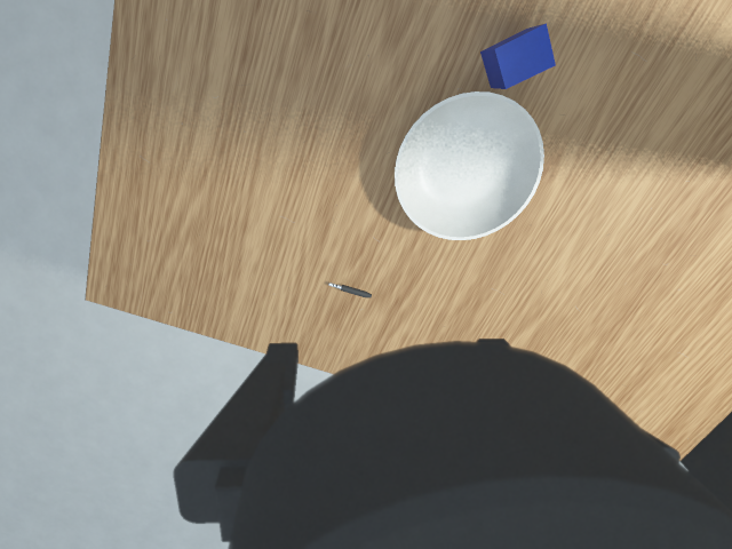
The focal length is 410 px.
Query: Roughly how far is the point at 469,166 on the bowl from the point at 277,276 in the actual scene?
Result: About 21.5 centimeters.
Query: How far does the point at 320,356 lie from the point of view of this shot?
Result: Looks like 46.9 centimeters.
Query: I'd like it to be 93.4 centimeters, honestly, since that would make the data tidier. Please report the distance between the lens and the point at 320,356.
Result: It's roughly 46.9 centimeters from the lens.
